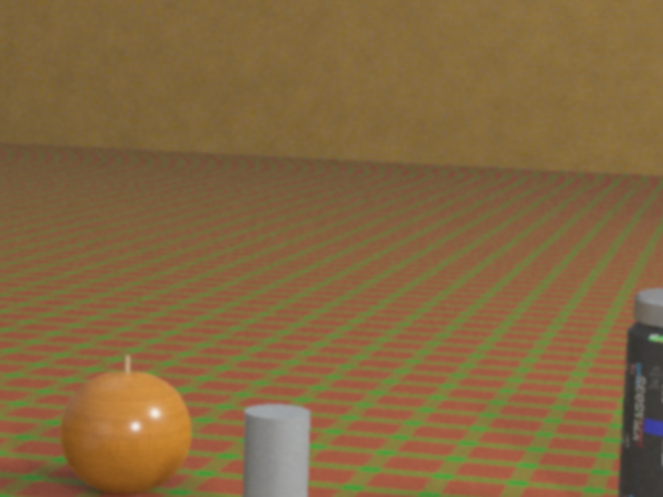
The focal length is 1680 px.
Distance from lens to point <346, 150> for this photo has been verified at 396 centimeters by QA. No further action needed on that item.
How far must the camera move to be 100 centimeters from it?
296 centimeters

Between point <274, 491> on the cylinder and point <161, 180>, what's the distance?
239 centimeters

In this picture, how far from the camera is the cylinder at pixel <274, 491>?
83 centimeters

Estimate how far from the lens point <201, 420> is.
118 centimeters

